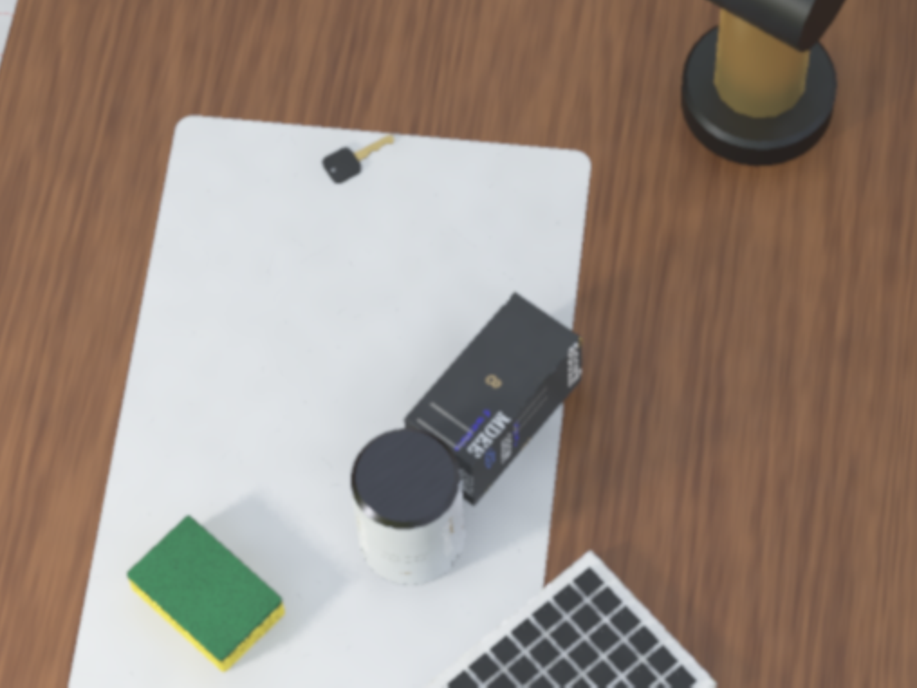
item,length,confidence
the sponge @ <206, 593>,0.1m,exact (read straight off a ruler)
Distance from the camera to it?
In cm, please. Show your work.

Real span: about 10.0 cm (your figure)
Endpoints: (155, 546), (257, 640)
Span in pixels = sqrt((257 - 155)^2 + (640 - 546)^2) = 139 px
Focal length: about 2890 px
Distance from the camera = focal length * real span / span in pixels = 2890 * 10.0 / 139 = 207.9 cm
